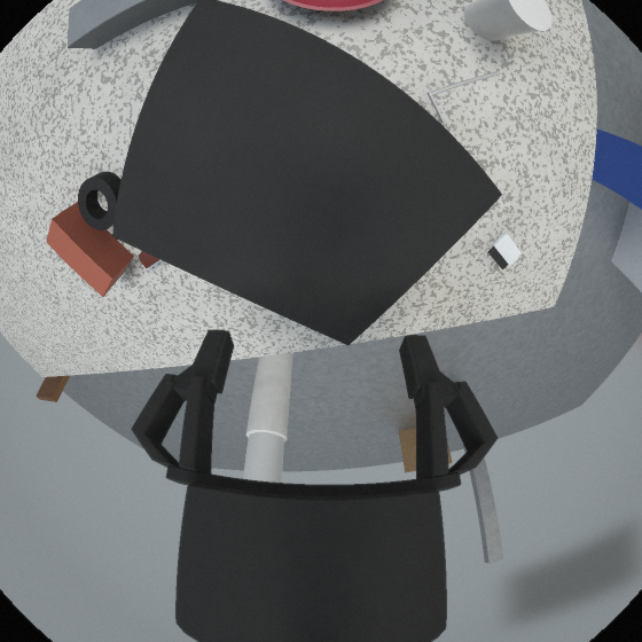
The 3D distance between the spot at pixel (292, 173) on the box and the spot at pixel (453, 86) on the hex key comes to 15 centimeters.
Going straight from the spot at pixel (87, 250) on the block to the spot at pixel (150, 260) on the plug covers 7.2 centimeters.
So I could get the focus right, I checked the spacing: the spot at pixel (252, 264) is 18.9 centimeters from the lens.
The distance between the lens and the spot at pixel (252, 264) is 18.9 centimeters.
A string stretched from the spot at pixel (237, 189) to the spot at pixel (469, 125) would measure 19.1 centimeters.
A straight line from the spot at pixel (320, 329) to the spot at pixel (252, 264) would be 8.7 centimeters long.
